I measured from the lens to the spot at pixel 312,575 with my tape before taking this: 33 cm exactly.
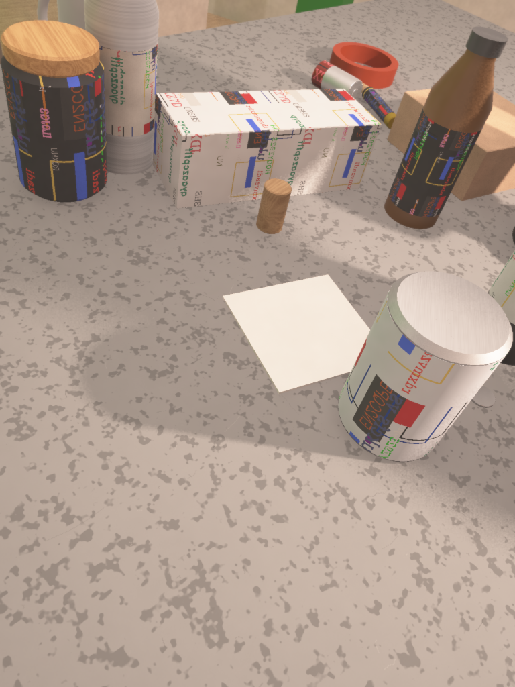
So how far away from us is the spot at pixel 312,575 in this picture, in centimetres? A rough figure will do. 33 cm
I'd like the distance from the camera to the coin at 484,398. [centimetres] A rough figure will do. 45 cm
